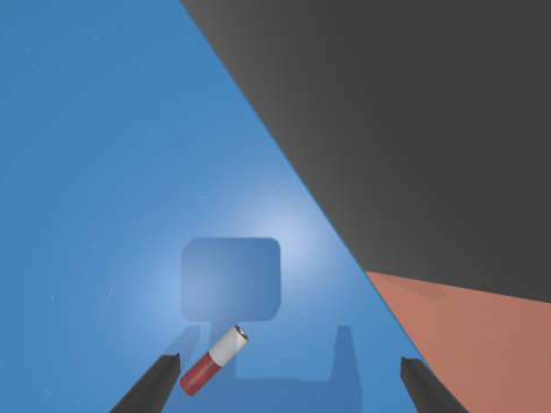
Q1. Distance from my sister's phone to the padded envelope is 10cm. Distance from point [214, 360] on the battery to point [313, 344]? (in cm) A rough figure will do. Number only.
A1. 7

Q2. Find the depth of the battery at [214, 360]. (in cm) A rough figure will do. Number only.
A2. 22

